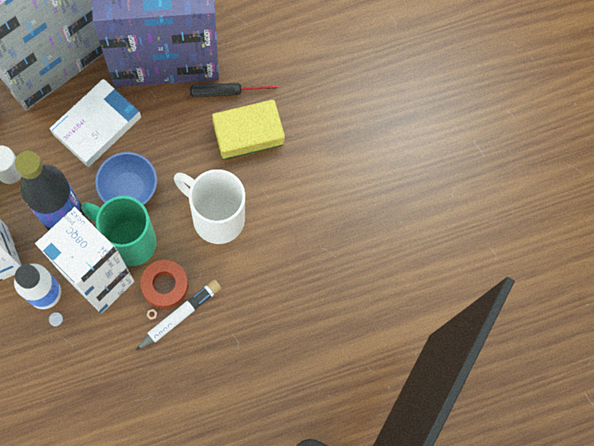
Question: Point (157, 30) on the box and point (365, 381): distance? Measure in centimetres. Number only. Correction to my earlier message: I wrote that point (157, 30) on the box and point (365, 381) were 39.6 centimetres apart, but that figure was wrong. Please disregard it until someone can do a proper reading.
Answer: 54.9

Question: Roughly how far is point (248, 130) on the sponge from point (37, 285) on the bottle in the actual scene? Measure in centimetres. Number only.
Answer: 36.8

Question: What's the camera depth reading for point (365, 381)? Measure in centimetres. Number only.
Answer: 125.2

